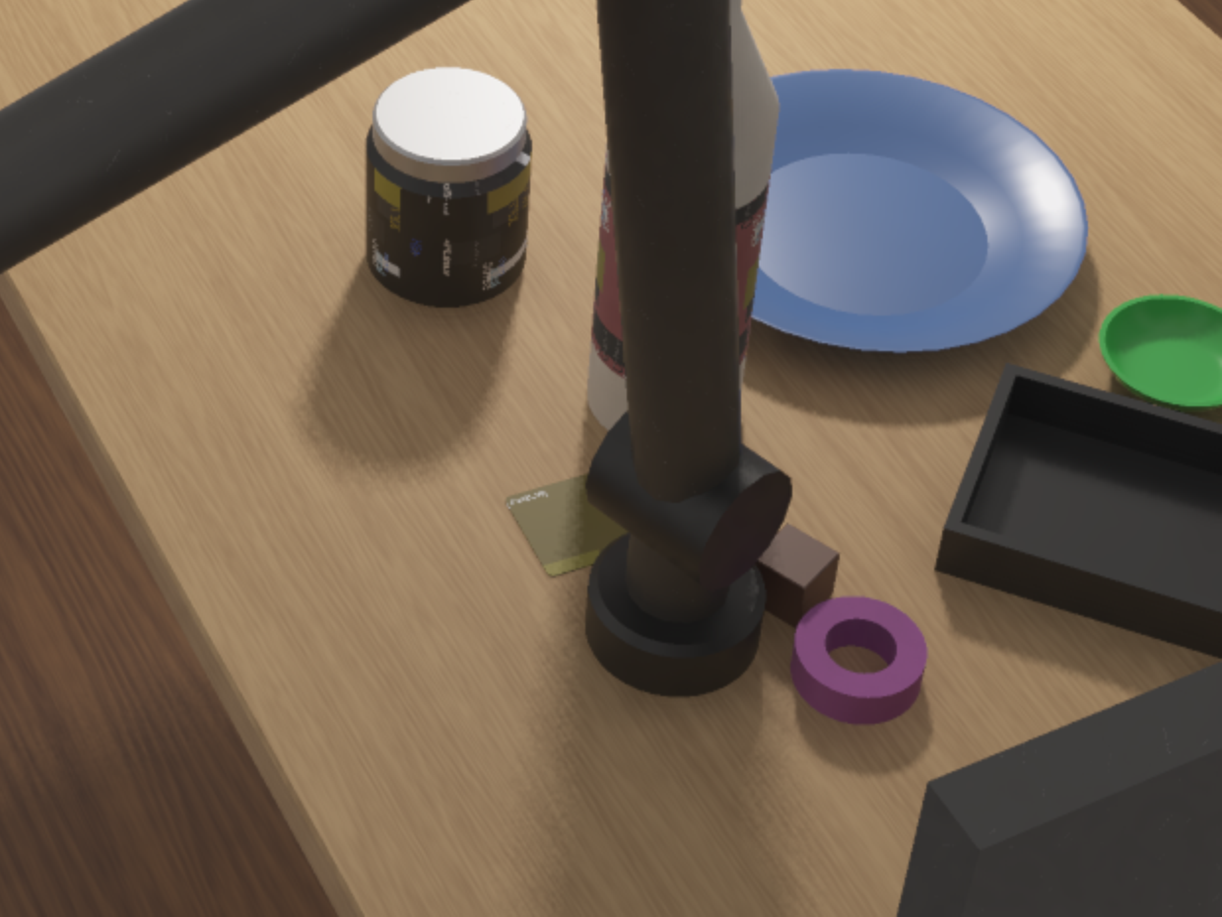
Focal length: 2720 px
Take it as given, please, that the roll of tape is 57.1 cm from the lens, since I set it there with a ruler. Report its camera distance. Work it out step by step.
Distance from the camera = 57.1 cm (as stated)
So the depth is 57.1 cm.
